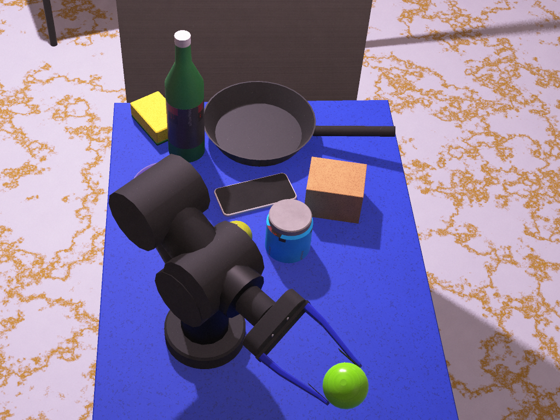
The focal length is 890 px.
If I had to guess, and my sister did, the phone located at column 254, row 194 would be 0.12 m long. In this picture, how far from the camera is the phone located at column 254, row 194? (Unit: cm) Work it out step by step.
True size ≈ 15.5 cm
Edge pixels: (218, 203), (291, 186)
Apparent size = √((291 − 218)² + (203 − 186)²) = 75 px
Depth = focal length × true size ÷ apparent size = 890 × 15.5 ÷ 75 = 183.9 cm
